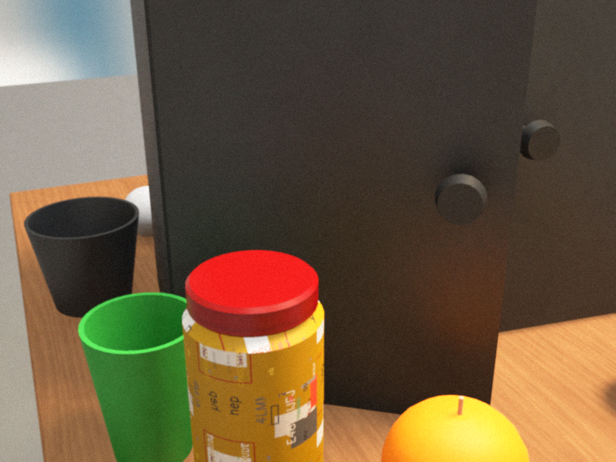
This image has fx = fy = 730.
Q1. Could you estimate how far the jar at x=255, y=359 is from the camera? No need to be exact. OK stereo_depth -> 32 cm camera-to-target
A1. The camera is 32 cm from the jar at x=255, y=359.

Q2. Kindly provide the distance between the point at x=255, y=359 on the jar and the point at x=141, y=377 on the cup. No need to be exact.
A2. It comes to 11 cm.

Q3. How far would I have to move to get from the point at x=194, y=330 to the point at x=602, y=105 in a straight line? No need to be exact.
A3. 35 cm

